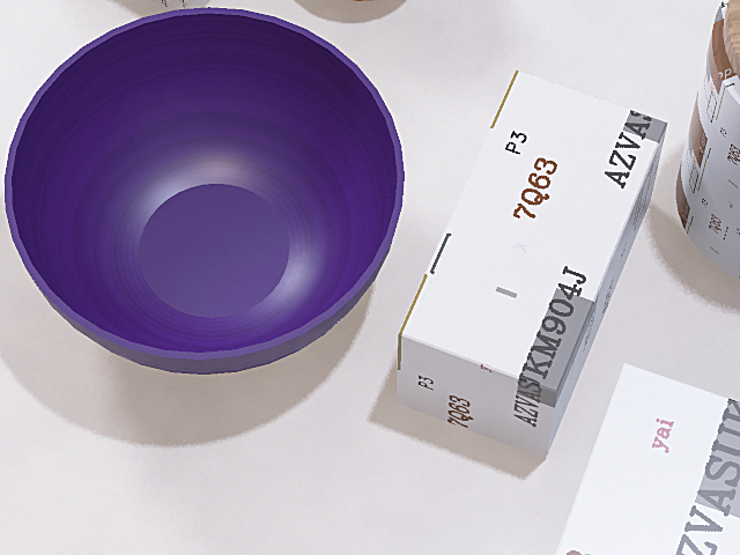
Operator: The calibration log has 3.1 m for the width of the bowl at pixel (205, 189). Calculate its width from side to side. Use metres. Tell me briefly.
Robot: About 0.162 m, going by the photo. Is 3.1 m a typo?
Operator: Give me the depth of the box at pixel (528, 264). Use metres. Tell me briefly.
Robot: Looks like 0.956 m.
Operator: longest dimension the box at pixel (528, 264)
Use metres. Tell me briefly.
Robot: 0.146 m.
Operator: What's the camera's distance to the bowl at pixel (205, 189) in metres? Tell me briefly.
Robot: Approximately 1.045 m.
